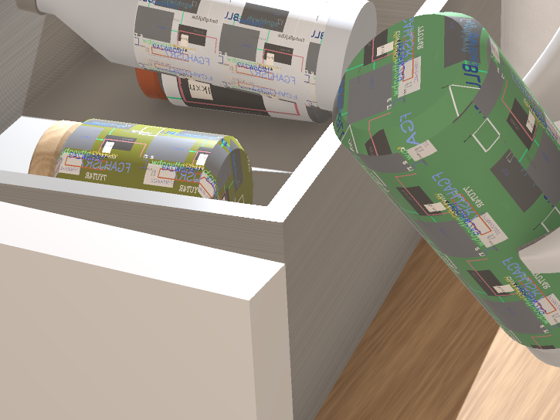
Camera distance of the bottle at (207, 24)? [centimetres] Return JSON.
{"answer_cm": 99.3}
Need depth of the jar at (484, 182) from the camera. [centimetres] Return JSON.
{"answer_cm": 59}
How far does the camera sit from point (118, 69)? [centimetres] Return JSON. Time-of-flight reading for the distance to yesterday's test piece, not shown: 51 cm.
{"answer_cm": 117.2}
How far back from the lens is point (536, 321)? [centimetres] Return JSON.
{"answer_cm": 64.3}
